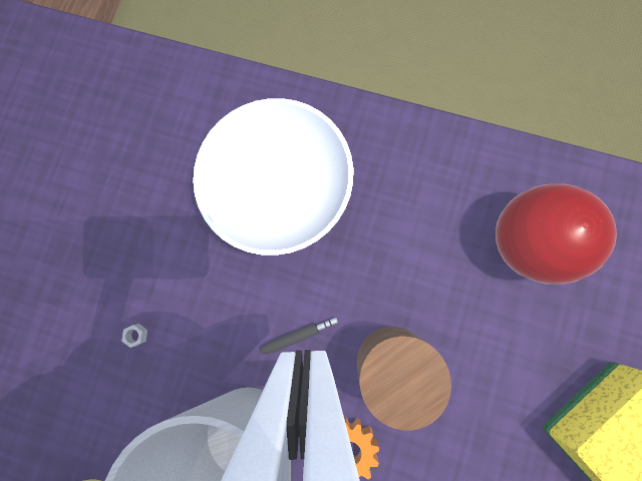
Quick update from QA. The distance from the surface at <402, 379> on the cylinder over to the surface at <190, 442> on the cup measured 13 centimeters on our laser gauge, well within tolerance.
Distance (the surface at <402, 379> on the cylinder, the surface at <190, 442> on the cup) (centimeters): 13
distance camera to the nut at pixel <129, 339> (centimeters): 23.6
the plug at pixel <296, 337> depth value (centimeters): 22.5
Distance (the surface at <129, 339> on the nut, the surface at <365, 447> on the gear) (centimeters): 16.9
